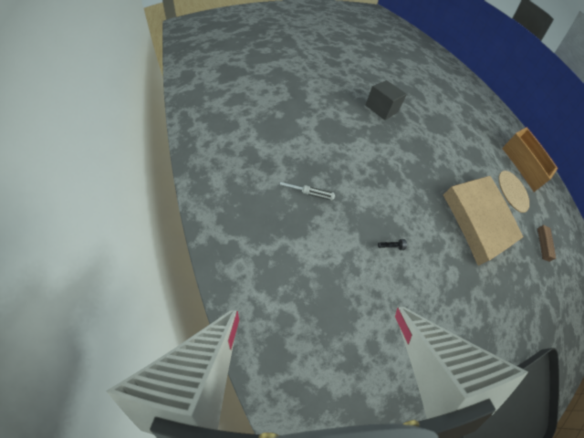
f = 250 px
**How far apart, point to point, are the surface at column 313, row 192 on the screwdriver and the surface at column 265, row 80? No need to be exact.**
It comes to 29 cm.

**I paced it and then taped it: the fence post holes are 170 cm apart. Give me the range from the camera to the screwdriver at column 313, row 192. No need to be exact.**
Maybe 34 cm.

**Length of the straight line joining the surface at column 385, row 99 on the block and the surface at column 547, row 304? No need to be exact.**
51 cm

